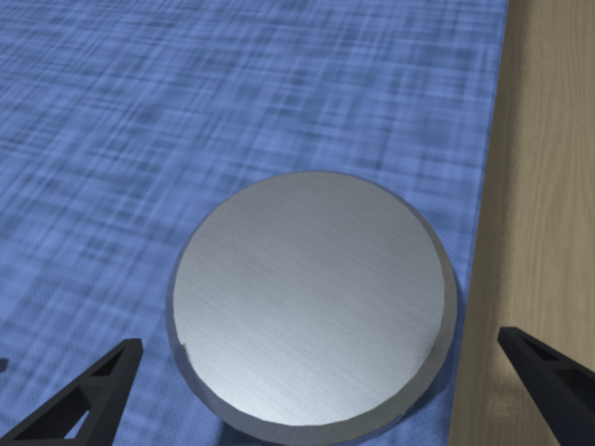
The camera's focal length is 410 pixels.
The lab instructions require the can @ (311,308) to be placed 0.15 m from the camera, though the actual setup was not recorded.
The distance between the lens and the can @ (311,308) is 0.113 m.
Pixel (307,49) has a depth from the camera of 0.229 m.
